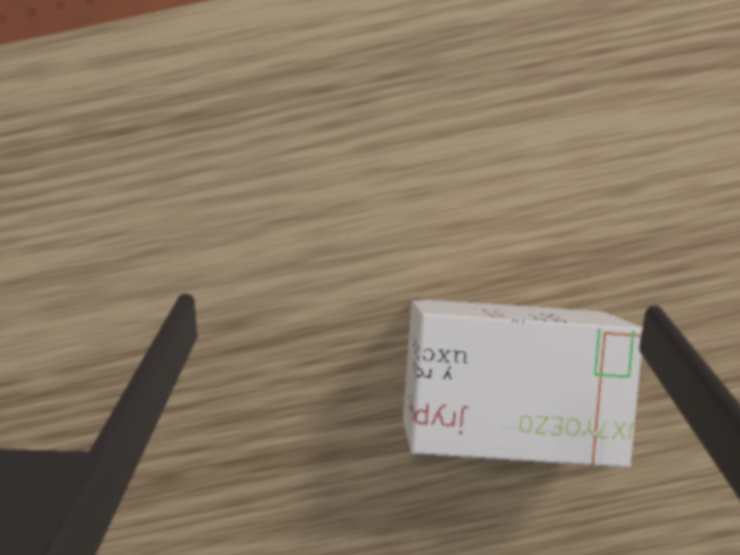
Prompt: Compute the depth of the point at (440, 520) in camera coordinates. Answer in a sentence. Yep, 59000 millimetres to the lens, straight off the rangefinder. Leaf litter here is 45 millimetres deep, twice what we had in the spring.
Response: That 59000 millimetres doesn't fit this picture. I'd estimate 286 millimetres.

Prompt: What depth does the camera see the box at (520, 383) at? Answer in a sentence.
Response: The depth is 240 millimetres.

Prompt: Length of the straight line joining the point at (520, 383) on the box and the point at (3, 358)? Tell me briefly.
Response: approx 187 millimetres

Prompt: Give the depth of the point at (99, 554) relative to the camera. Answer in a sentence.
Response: That's 284 millimetres.

